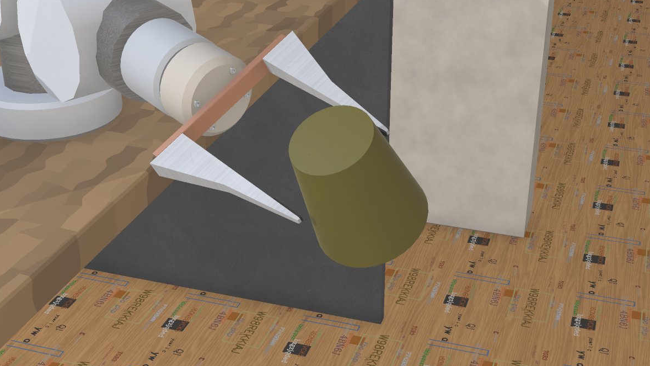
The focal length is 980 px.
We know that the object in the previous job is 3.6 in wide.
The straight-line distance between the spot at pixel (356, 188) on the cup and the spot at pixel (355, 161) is 0.7 in.
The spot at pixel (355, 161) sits 21.3 in from the camera.
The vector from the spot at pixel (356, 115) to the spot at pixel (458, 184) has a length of 53.9 in.
